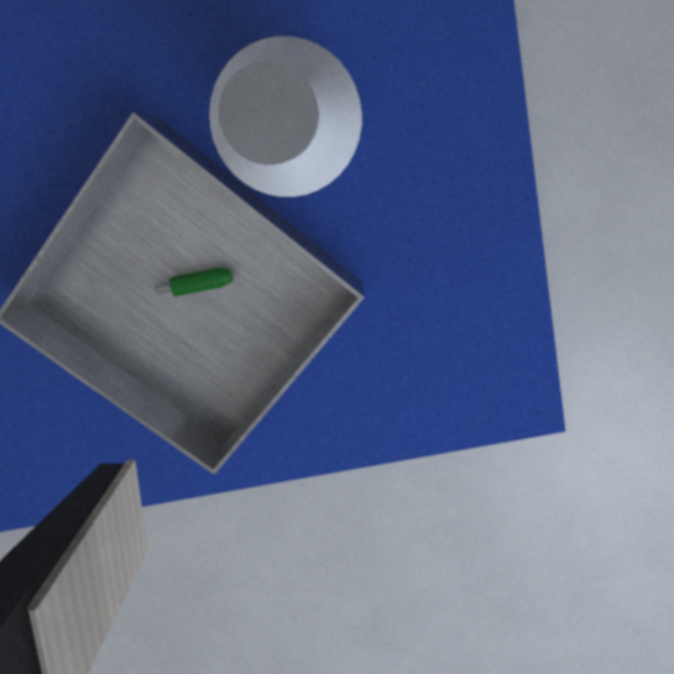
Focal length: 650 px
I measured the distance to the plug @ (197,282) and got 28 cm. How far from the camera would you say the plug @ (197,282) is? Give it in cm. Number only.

28

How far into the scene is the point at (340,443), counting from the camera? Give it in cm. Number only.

31.3

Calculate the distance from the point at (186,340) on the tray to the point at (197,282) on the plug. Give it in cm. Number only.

3.2

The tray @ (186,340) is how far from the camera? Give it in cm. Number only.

29.7

